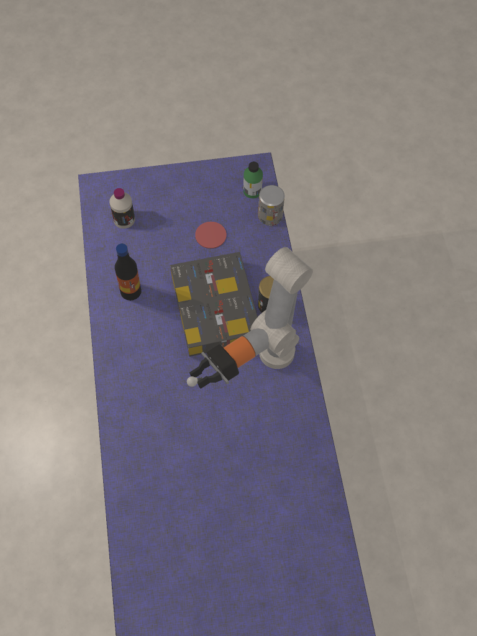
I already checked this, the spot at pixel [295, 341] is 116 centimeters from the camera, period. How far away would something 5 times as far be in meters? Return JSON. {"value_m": 5.8}
